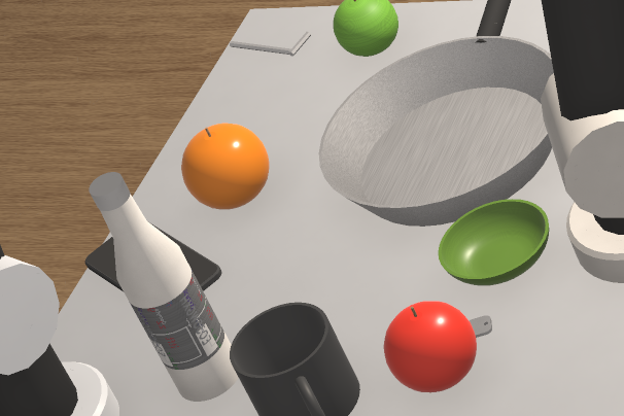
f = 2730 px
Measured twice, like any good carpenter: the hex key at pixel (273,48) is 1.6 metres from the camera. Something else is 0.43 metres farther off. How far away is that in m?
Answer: Going by the figure you gave, it's 2.03 metres.
